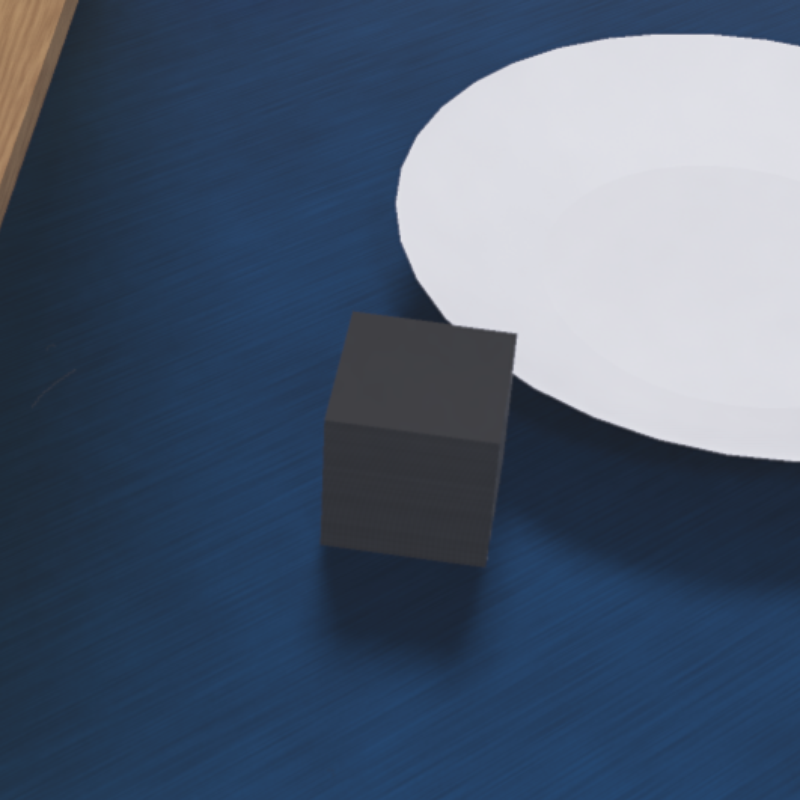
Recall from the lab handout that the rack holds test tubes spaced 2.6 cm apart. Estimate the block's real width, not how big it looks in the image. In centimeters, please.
I'd put it at 4.1 cm.
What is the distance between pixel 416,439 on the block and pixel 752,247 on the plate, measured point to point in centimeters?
~16.5 cm
